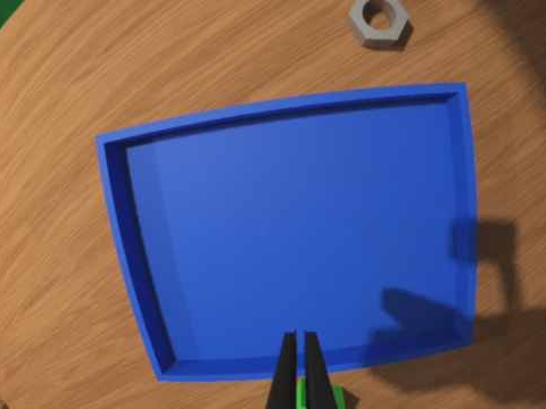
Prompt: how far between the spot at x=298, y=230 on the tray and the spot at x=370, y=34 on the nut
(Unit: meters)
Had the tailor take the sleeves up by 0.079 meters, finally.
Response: Approx. 0.151 meters.

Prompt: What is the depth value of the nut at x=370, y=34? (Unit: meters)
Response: Approx. 0.21 meters.

